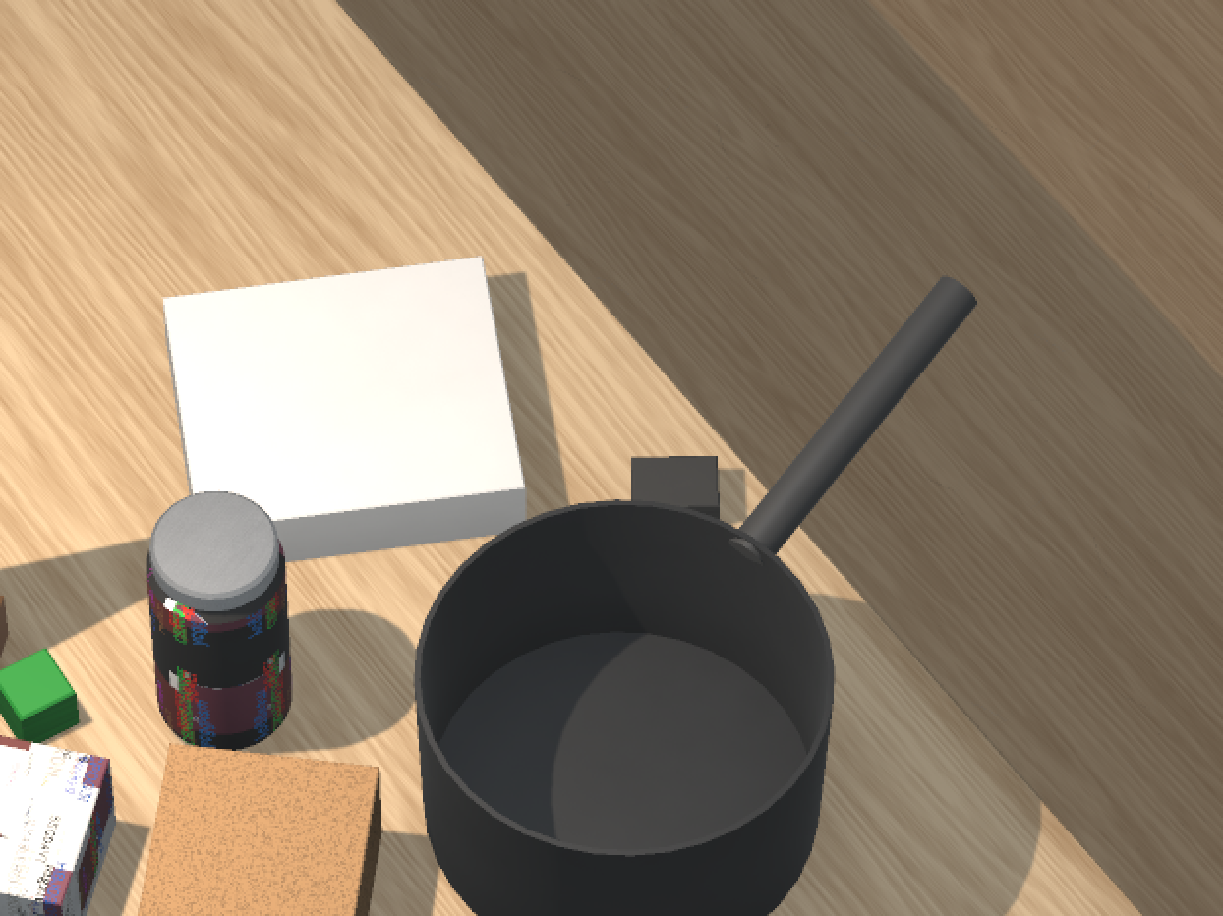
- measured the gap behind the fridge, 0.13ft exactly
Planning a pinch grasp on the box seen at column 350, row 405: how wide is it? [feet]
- Somewhere near 0.5ft.
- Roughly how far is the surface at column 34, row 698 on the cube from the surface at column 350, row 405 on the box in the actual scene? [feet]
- The distance is about 0.7ft.
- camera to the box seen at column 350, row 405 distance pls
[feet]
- Depth: 11.5ft.
